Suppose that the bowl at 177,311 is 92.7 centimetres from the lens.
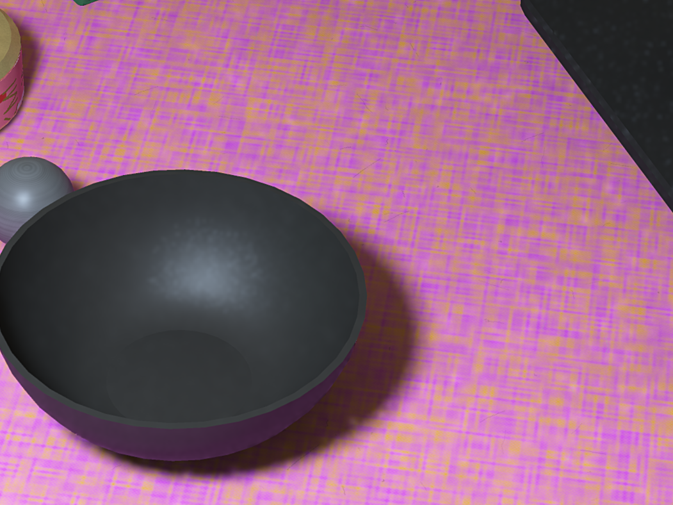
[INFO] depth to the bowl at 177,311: 92.7 centimetres
